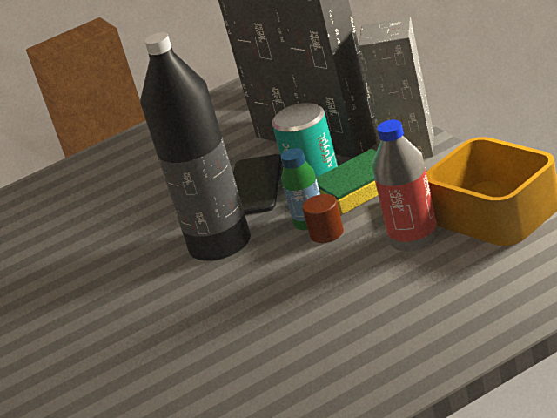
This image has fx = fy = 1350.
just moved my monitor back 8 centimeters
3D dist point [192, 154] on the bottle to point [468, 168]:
37 centimeters.
